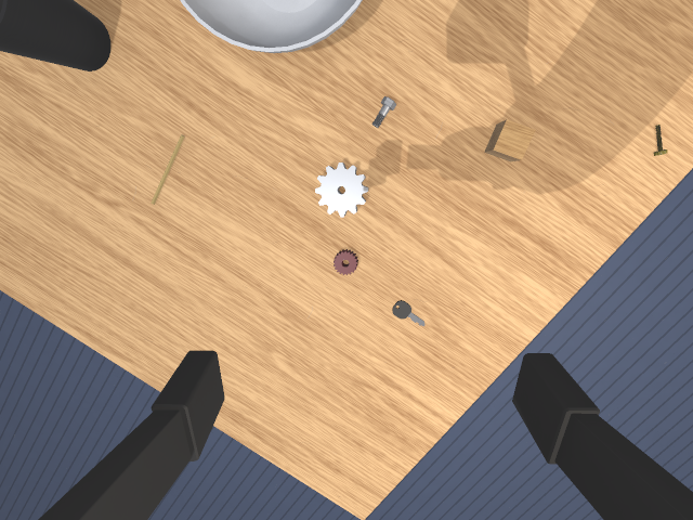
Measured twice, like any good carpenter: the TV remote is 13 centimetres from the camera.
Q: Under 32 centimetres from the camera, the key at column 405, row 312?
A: no
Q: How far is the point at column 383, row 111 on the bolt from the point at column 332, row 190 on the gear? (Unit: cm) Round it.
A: ~9 centimetres
